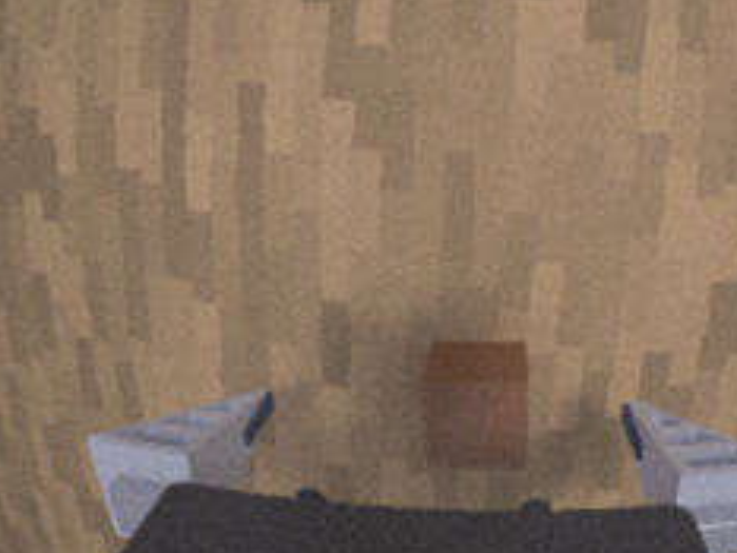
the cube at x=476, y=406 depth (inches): 7
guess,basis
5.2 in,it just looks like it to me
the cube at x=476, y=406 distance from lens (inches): 7
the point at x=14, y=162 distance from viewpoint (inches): 8.9
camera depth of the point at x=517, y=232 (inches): 7.5
